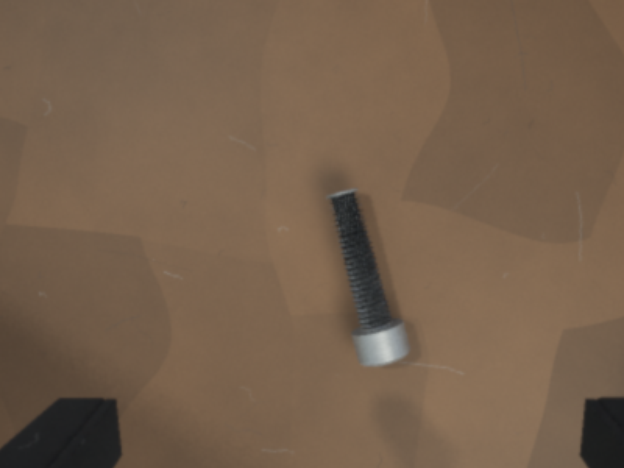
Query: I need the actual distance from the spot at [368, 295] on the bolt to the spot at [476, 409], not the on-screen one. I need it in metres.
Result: Approx. 0.061 m.
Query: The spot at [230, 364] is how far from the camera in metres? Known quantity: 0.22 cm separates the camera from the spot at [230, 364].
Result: Roughly 0.221 m. The 0.22 cm figure must have the wrong number or unit.
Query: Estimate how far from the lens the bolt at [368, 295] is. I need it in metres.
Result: Approx. 0.203 m.
